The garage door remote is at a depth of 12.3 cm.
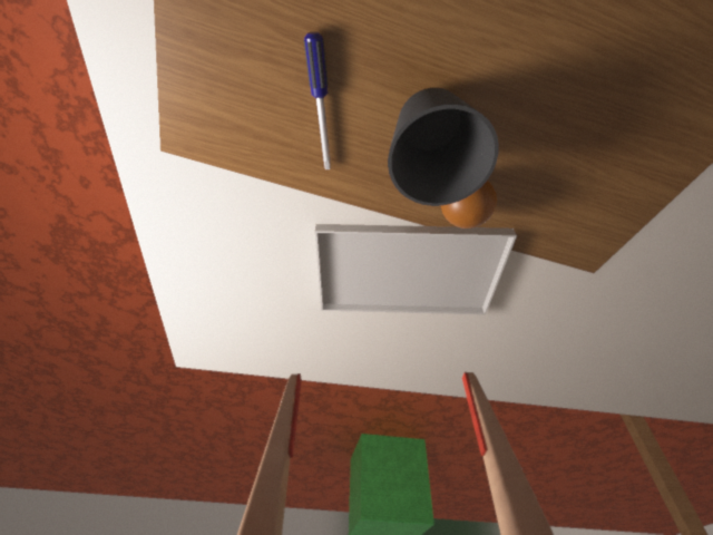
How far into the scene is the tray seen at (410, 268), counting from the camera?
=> Approximately 49.7 cm.
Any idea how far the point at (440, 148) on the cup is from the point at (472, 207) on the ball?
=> Approximately 6.9 cm.
